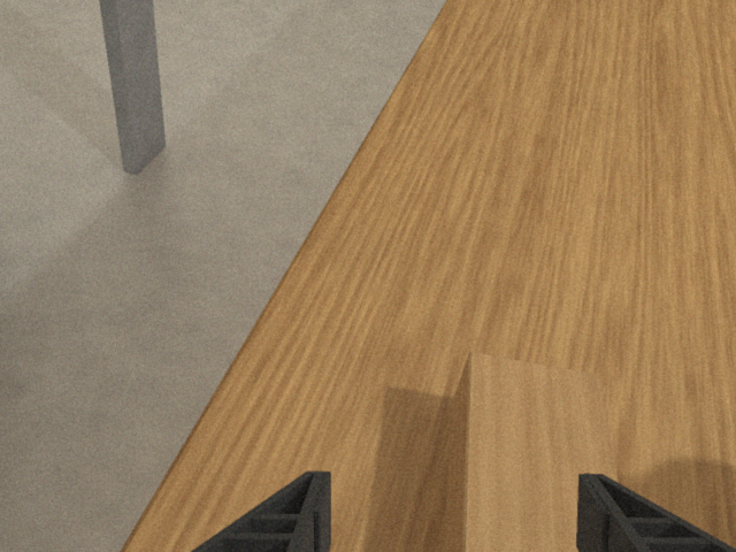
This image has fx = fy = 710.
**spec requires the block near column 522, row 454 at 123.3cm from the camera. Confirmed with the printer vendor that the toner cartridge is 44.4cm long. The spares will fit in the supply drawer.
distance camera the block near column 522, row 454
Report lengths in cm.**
20.1cm.

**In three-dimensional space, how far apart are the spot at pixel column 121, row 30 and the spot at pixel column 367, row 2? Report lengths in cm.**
122.9cm.

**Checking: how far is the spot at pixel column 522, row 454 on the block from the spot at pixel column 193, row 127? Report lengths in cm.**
166.9cm.

